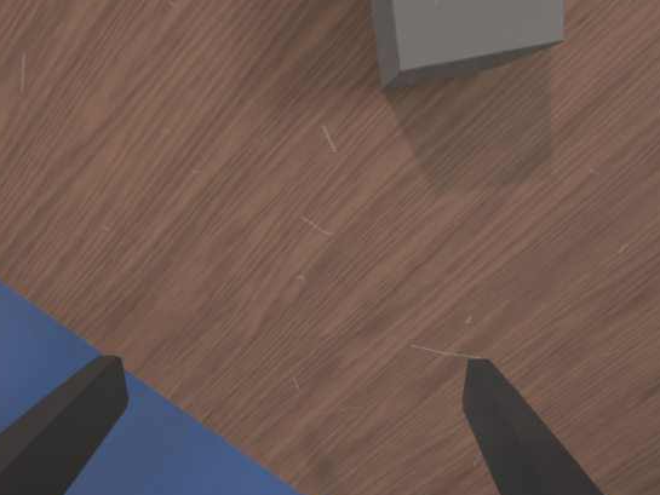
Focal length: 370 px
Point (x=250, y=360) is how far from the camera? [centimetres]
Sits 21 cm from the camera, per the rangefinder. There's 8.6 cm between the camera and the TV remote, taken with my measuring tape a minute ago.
21 cm
